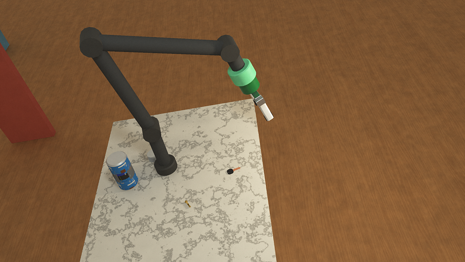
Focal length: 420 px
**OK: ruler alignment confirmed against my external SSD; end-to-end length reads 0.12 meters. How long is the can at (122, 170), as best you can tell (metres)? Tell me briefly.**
I make the can at (122, 170) about 0.13 meters.

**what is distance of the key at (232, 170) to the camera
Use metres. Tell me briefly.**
1.35 meters from the camera.

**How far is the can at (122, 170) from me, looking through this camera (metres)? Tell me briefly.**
Roughly 1.3 meters.

